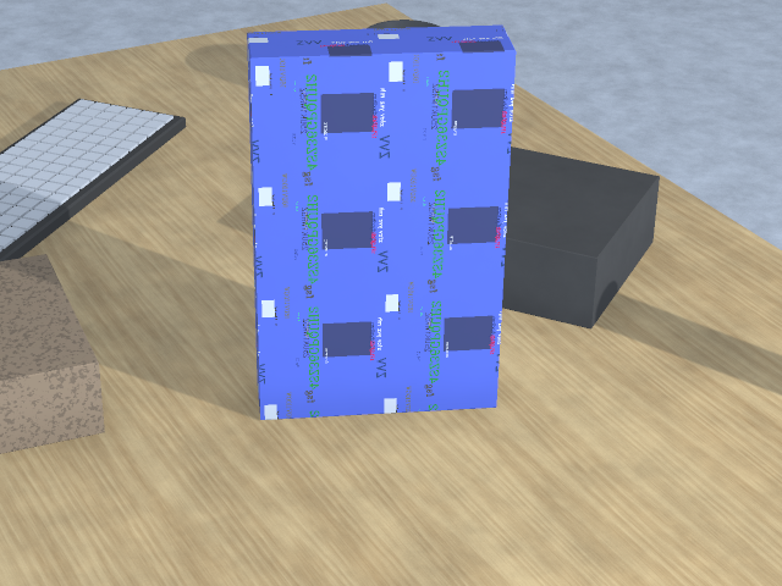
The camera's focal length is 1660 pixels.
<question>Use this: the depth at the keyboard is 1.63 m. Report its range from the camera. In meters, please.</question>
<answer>The camera is 1.63 m from the keyboard.</answer>
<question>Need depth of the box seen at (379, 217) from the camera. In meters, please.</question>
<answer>The depth is 1.2 m.</answer>
